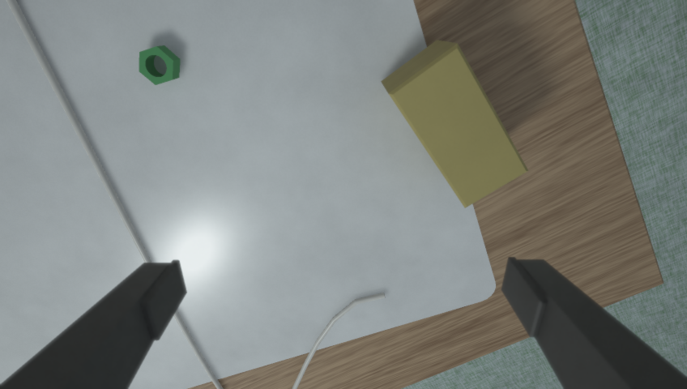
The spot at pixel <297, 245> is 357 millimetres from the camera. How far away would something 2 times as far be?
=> 714 millimetres
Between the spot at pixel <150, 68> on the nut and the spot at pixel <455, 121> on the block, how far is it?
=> Approximately 234 millimetres
